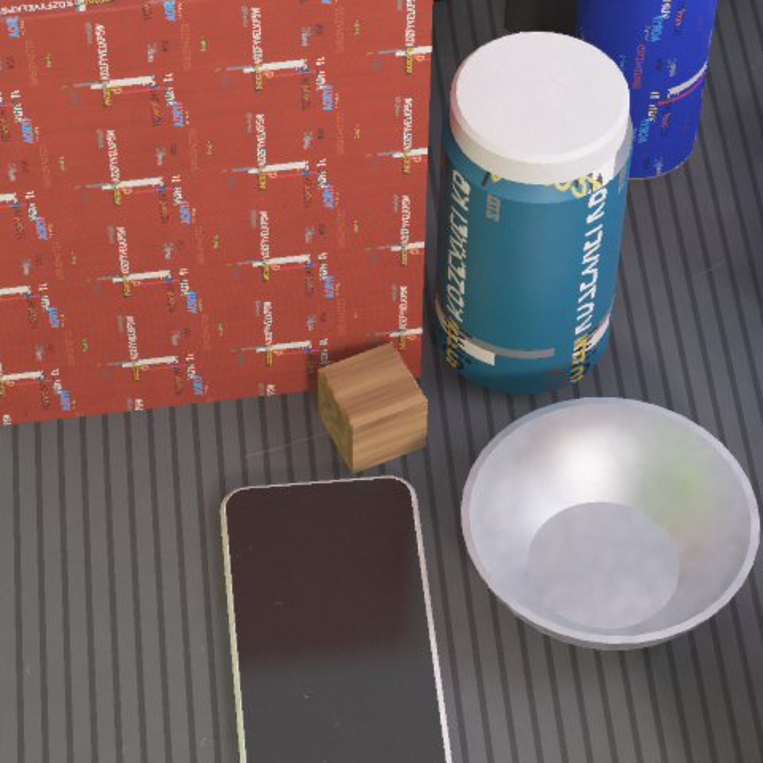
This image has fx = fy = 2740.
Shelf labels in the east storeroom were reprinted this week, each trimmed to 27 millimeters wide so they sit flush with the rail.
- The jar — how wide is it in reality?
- Roughly 66 millimeters
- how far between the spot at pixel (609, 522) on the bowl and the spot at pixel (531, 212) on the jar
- Roughly 127 millimeters
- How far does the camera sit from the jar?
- Roughly 960 millimeters
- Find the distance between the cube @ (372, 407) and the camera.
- Roughly 1013 millimeters
